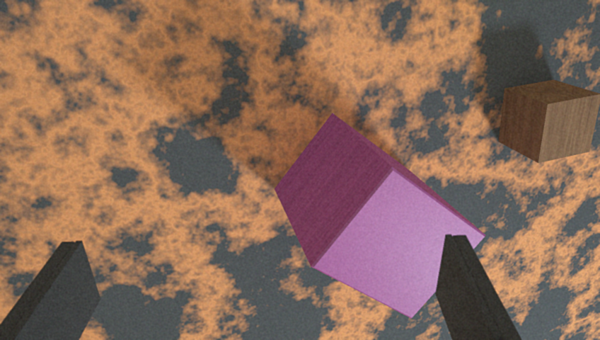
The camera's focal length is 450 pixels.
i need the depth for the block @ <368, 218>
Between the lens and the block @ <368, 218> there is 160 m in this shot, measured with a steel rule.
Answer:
It looks closer to 160 mm, so I'd double-check that 160 m.
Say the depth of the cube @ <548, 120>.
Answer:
Its depth is about 209 mm.
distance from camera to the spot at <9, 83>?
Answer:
The camera is 172 mm from the spot at <9, 83>.
